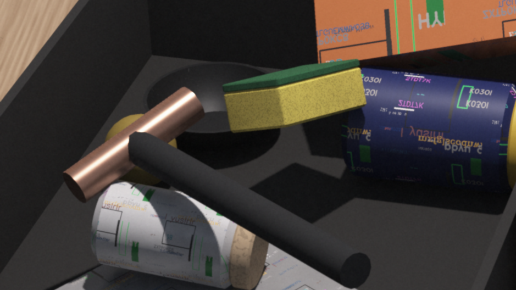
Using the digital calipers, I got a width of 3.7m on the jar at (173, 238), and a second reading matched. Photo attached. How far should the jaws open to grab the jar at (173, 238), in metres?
Roughly 0.06m. The 3.7m figure must have the wrong number or unit.
